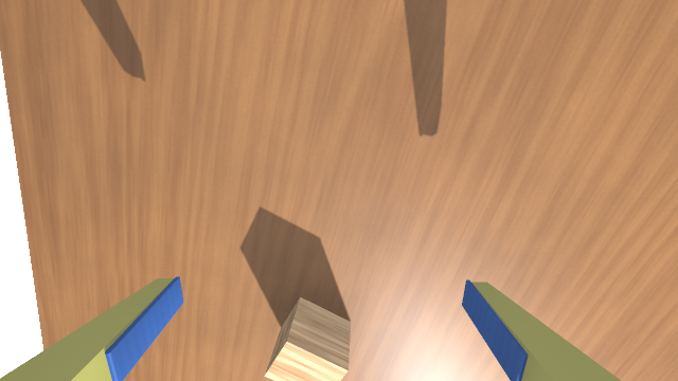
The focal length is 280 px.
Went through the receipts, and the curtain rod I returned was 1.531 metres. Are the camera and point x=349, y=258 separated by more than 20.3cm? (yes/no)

no

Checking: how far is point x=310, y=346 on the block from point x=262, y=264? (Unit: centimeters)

approx. 4.3cm

